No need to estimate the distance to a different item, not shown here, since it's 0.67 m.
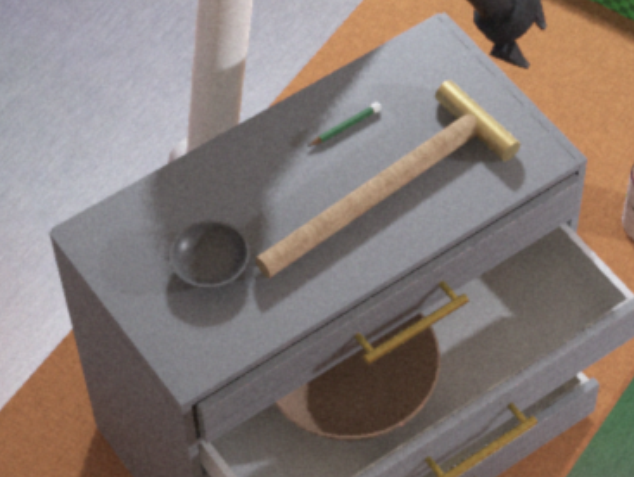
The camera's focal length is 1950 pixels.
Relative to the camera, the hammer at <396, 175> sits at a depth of 2.06 m.
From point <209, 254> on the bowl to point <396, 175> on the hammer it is 0.21 m.
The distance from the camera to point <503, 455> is 2.3 m.
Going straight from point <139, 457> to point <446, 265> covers 0.46 m.
